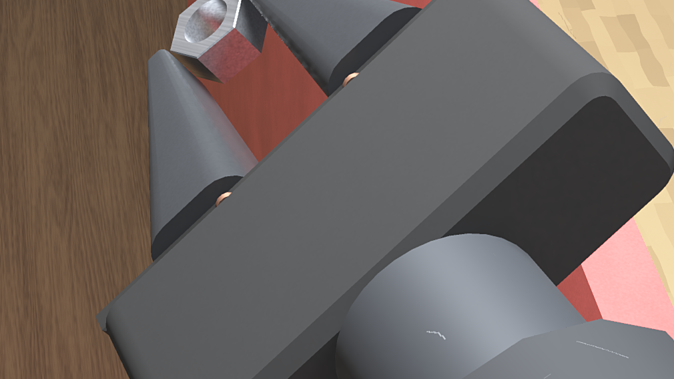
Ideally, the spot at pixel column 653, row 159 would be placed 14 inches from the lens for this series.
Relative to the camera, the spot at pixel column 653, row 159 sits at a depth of 12 inches.
